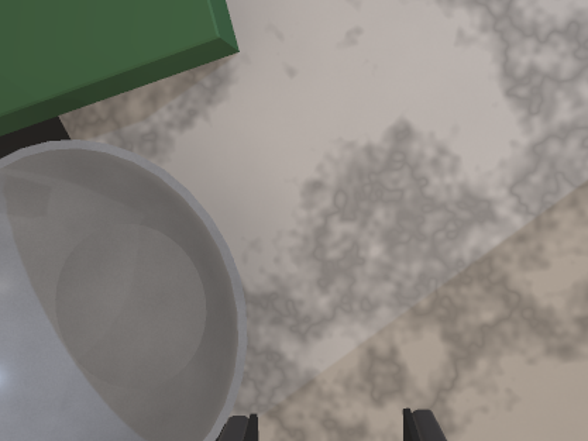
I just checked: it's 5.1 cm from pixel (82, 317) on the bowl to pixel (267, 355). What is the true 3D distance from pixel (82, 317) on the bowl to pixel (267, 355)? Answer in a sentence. It comes to 5.1 cm.
